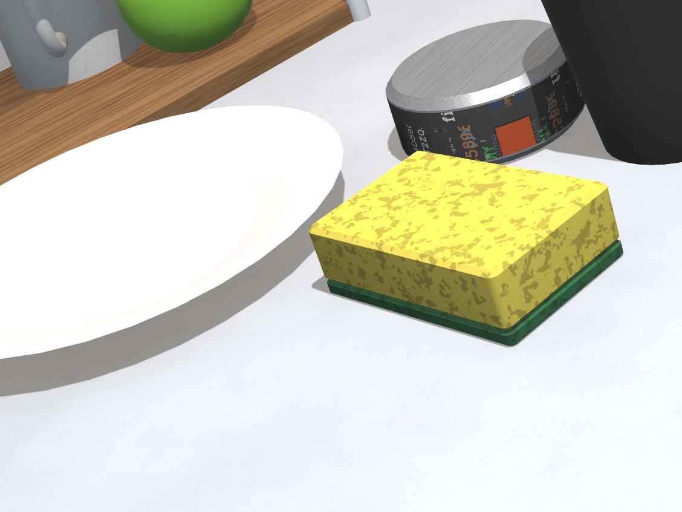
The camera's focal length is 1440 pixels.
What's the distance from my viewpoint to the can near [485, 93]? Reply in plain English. 59.9 cm, roughly.
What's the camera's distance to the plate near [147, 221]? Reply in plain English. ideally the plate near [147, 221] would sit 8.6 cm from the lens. The plate near [147, 221] sits about 66.7 cm away.
